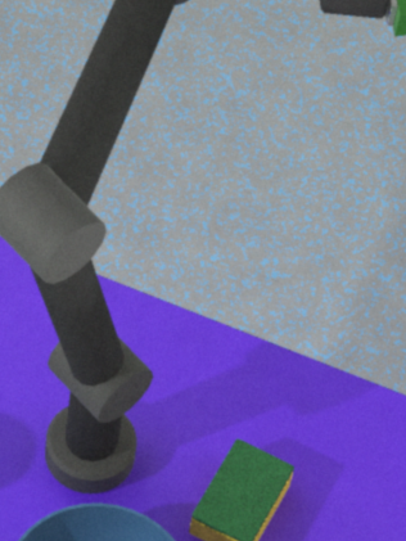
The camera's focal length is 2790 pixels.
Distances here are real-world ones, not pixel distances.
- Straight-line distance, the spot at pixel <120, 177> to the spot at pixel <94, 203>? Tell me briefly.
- Approximately 0.06m.
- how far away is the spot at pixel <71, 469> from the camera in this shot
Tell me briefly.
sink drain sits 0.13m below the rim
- I'd estimate 2.61m.
